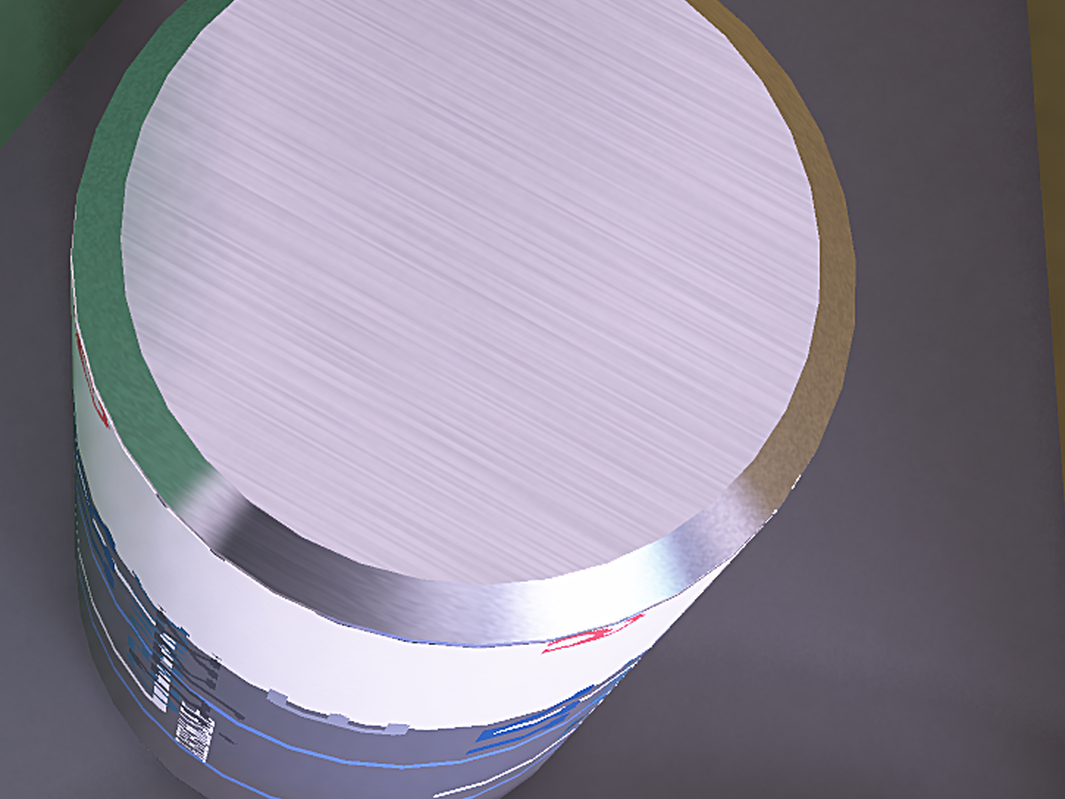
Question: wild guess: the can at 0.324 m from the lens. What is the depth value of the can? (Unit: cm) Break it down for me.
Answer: Physical span: about 6.4 cm
Edge pixels: (117, 85), (685, 607)
Apparent span = sqrt((685 - 117)^2 + (607 - 85)^2) = 771 px
Focal length: about 2870 px
Distance from the camera = focal length * physical span / apparent span = 2870 * 6.4 / 771 = 23.8 cm
